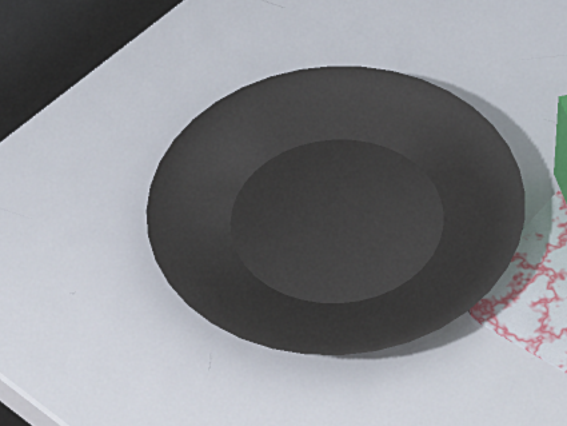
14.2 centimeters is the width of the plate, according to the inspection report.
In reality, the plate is 14.2 centimeters wide.
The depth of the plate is 76.3 centimeters.
